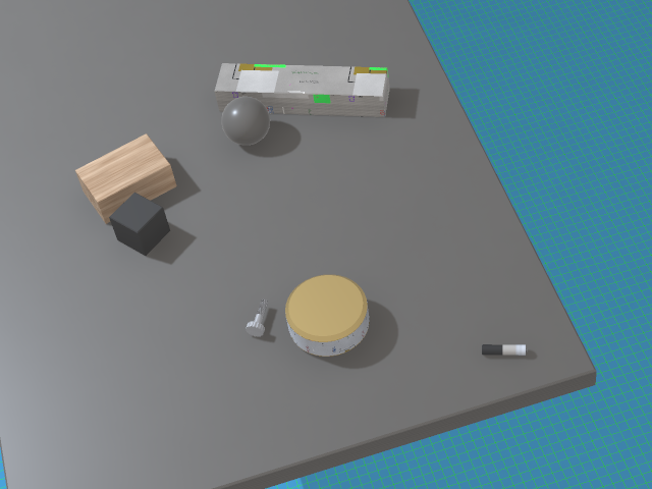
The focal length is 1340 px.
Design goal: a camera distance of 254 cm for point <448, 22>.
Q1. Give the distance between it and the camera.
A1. I'd say 287 cm.

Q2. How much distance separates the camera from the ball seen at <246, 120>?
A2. Looks like 153 cm.

